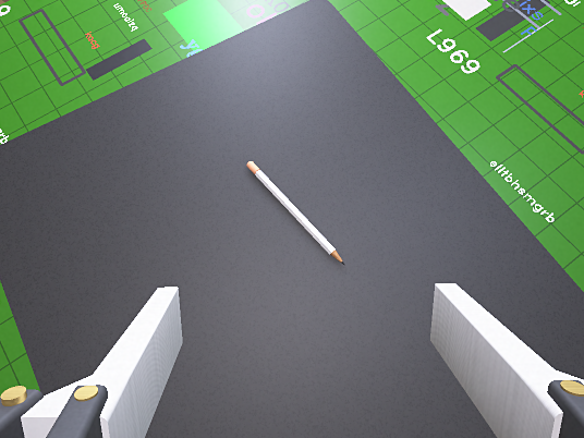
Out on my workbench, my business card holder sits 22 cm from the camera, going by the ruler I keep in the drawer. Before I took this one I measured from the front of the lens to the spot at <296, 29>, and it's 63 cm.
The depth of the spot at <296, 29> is 63 cm.
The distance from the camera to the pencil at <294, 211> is 51.3 cm.
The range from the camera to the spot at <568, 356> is 47 cm.
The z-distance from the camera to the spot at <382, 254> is 50.6 cm.
